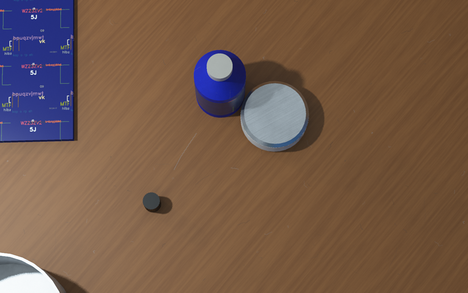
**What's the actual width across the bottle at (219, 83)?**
6 centimeters

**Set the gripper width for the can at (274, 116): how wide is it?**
8 centimeters

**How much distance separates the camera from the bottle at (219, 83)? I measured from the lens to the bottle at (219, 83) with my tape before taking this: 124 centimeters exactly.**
124 centimeters

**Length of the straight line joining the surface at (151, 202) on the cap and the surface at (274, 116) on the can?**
18 centimeters

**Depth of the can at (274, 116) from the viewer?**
132 centimeters

